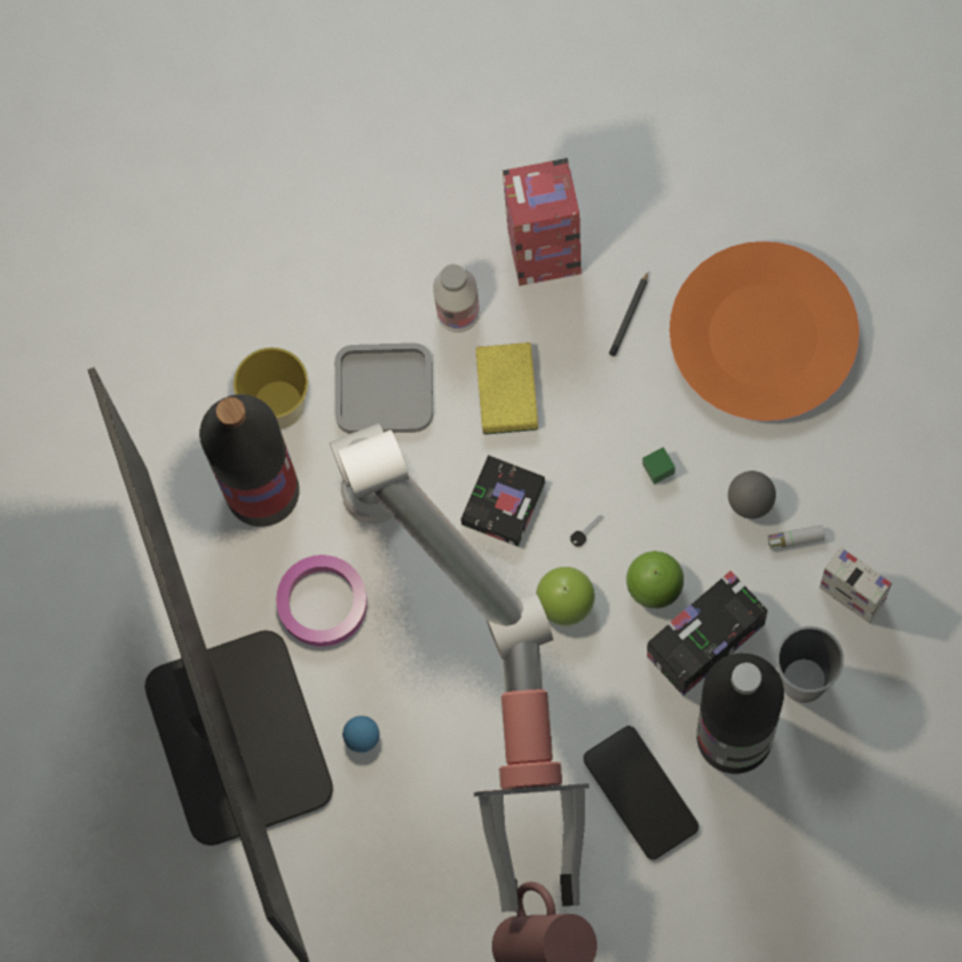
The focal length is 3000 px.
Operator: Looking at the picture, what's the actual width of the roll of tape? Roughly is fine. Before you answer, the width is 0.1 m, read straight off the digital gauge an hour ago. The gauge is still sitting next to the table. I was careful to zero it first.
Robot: 0.1 m
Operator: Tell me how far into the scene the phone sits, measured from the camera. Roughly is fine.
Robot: approx. 3.3 m
